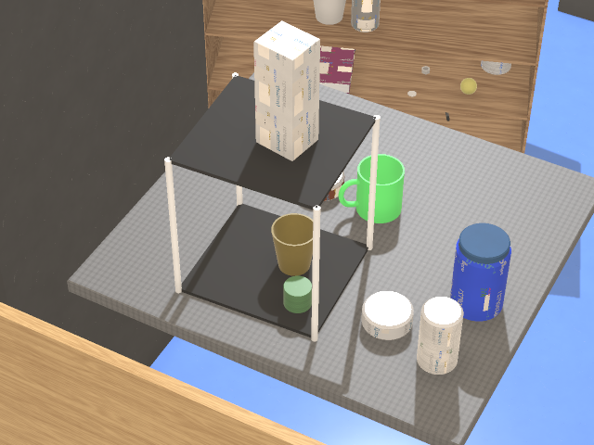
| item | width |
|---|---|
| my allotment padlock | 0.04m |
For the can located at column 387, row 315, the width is 0.08m.
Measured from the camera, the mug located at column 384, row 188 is 2.46m away.
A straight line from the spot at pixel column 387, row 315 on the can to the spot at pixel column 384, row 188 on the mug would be 0.26m long.
